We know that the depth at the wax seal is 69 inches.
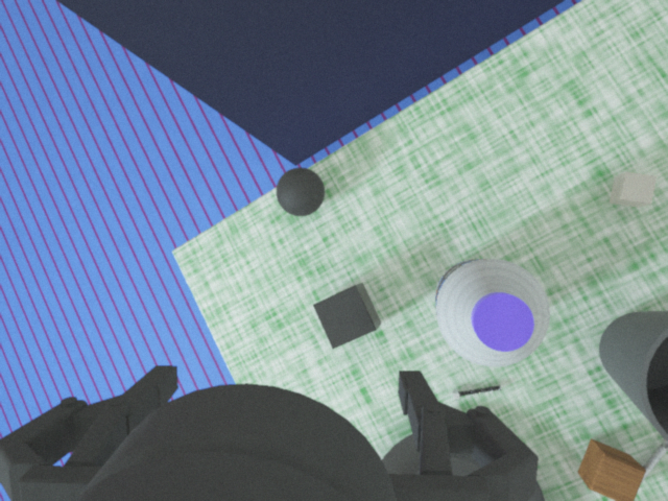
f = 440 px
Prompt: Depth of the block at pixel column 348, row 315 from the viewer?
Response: 13.9 inches.

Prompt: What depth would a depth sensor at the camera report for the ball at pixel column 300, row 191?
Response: 14.3 inches.

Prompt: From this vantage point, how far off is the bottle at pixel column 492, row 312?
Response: 9 inches.

